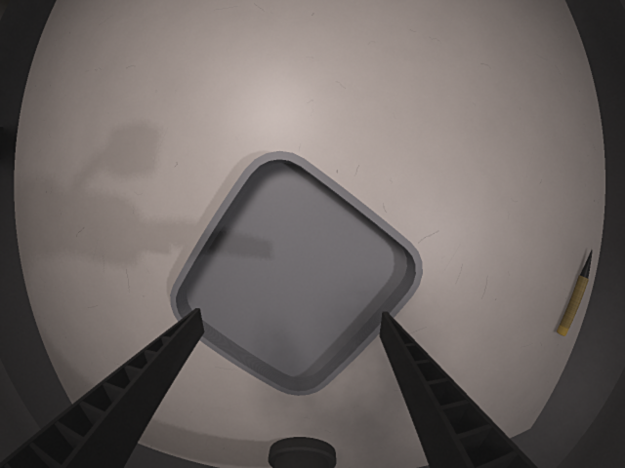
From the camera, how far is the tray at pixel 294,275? 21.4 cm.
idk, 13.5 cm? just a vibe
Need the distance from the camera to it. 21.4 cm.
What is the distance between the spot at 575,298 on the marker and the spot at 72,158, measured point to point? 66.1 cm.
